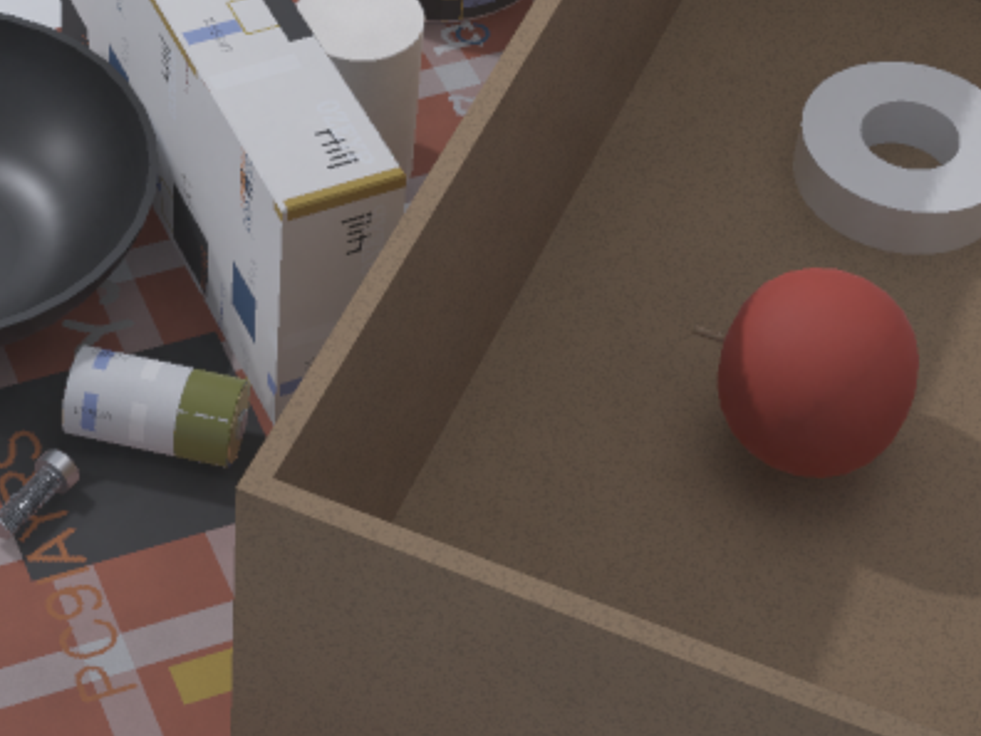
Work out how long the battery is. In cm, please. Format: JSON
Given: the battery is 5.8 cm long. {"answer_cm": 5.8}
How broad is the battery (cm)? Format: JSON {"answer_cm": 2.9}
